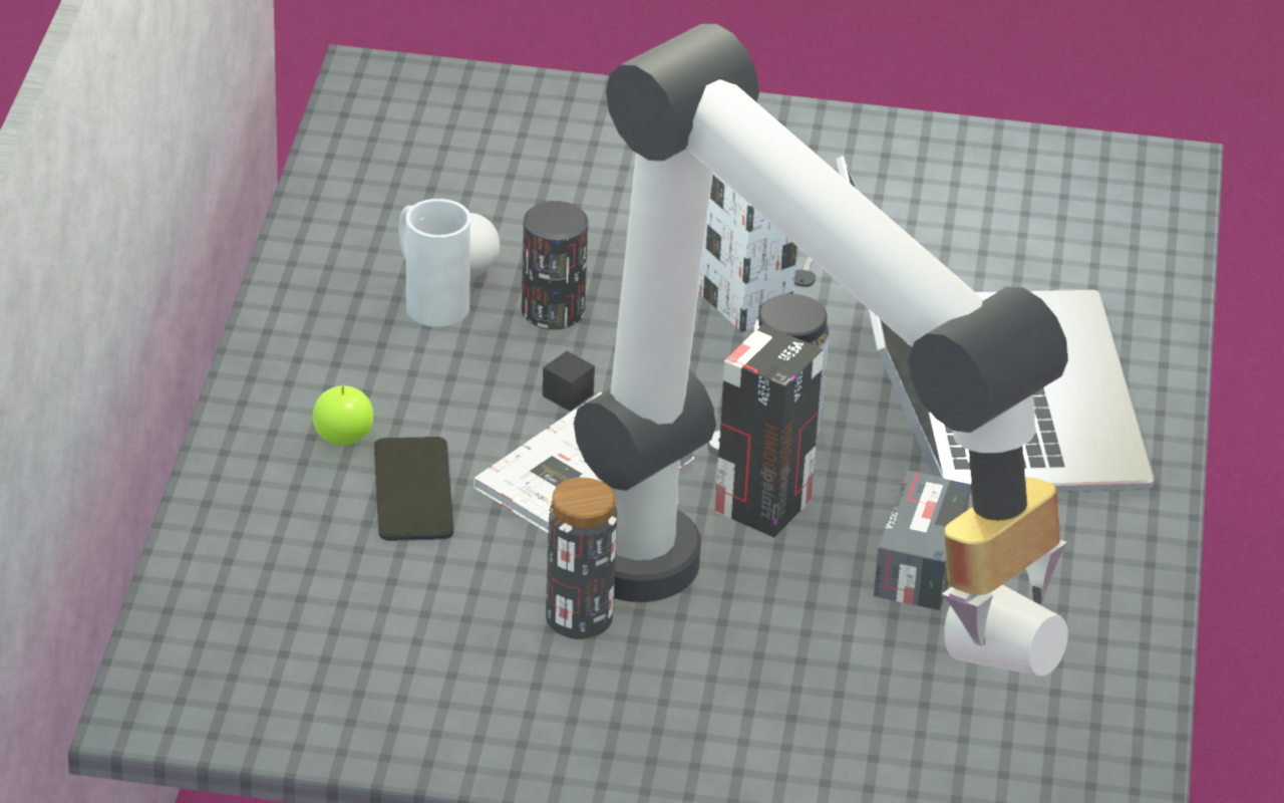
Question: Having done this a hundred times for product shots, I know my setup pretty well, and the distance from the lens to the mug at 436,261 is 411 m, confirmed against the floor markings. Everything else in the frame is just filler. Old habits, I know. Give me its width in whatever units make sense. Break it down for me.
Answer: 411 m can't be right, so I'll go by the picture.
Distance from the camera: about 411.0 cm
Edges: (406, 262), (469, 262)
Apparent size = 469 - 406 = 63 px
Focal length: about 4030 px
Real size = distance from the camera * apparent size / focal length = 411.0 * 63 / 4030 = 6.4 cm
